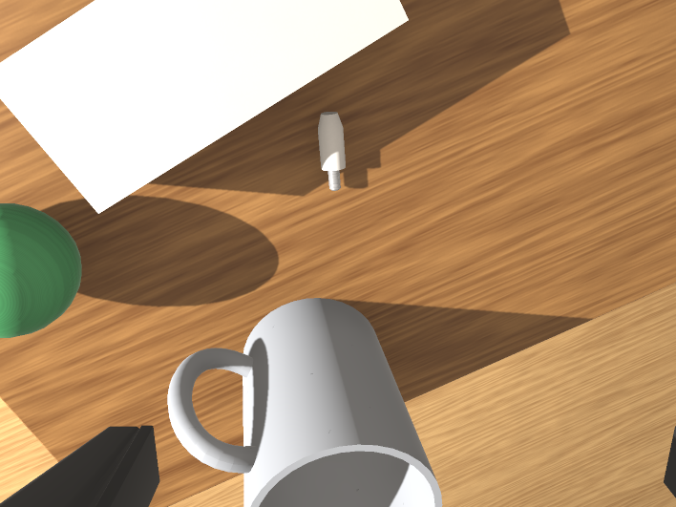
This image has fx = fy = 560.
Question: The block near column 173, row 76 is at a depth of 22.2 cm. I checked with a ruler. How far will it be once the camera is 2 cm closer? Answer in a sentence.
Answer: It works out to 20.2 cm.

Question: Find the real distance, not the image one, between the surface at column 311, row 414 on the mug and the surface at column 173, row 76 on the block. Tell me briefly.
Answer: 14.9 cm

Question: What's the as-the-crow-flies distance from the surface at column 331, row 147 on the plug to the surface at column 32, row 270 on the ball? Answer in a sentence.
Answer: It comes to 14.6 cm.

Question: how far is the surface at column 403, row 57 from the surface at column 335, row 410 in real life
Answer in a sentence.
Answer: I get 17.3 cm.

